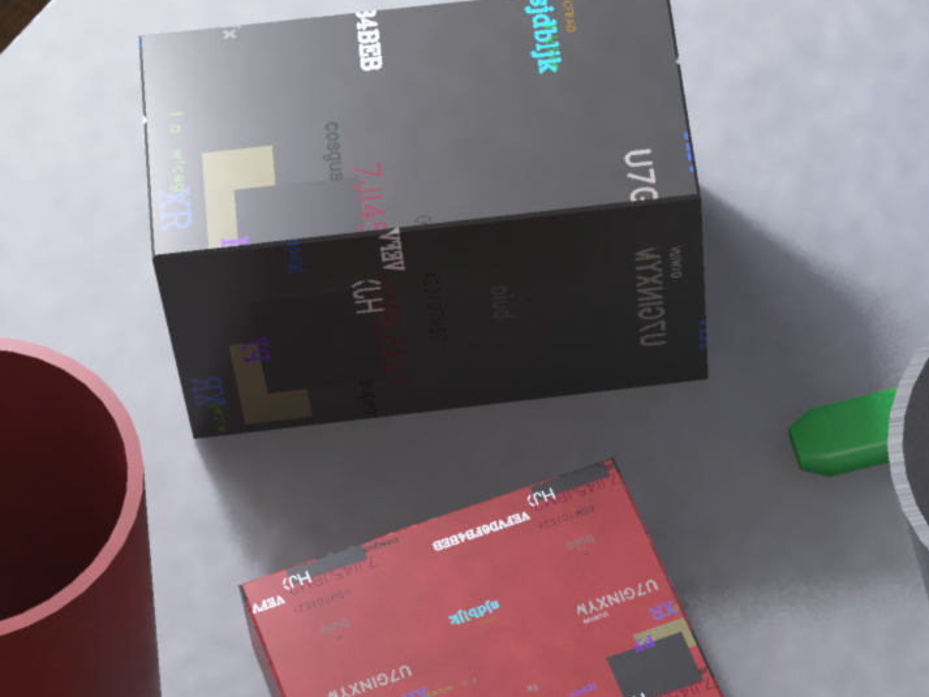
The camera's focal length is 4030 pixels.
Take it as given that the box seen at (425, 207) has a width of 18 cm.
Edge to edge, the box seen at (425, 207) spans 18 cm.
